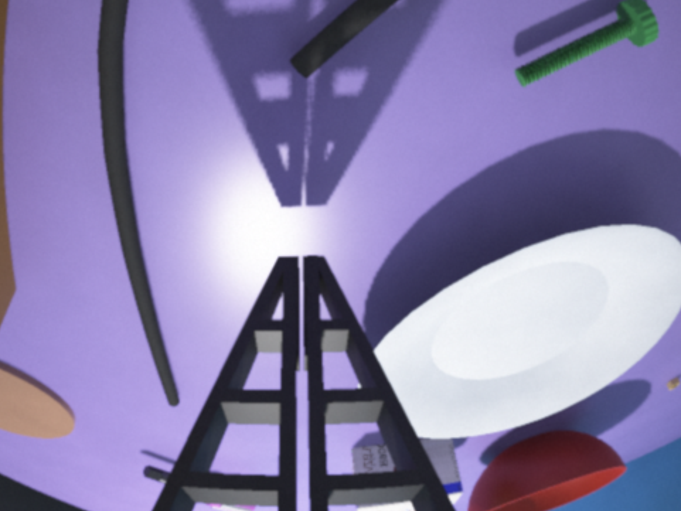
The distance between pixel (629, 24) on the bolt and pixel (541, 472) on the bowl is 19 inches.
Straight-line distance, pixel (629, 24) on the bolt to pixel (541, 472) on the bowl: 19 inches.
